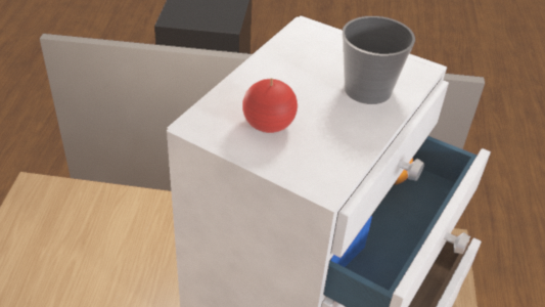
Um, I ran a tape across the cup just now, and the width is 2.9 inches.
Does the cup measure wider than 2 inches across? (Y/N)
Y

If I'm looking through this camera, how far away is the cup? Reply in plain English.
The distance between the lens and the cup is 30.9 inches.

